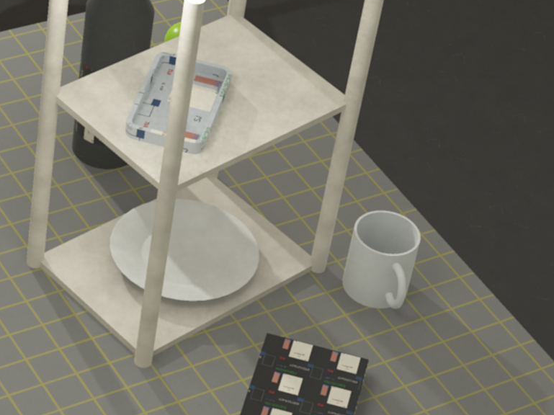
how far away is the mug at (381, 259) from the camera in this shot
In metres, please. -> Roughly 2.59 meters.
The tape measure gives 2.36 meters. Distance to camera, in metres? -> 2.36 meters.
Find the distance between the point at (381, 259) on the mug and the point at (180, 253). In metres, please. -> Roughly 0.24 meters.
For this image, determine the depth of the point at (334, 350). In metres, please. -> Roughly 2.31 meters.
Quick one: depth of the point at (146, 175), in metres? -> Roughly 2.14 meters.
